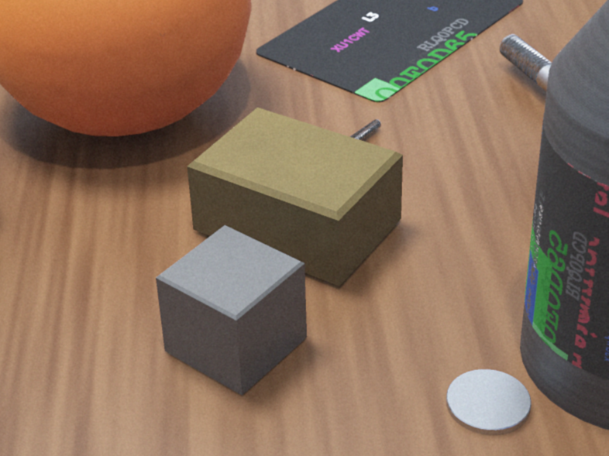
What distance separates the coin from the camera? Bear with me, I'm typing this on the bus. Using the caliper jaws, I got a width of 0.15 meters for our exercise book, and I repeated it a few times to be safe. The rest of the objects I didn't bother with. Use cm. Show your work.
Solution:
Physical size ~ 1.9 cm
Edge pixels: (446, 402), (531, 402)
Apparent size = 531 - 446 = 85 px
Focal length ~ 1240 px
Distance from the camera = focal length * physical size / apparent size = 1240 * 1.9 / 85 = 27.7 cm
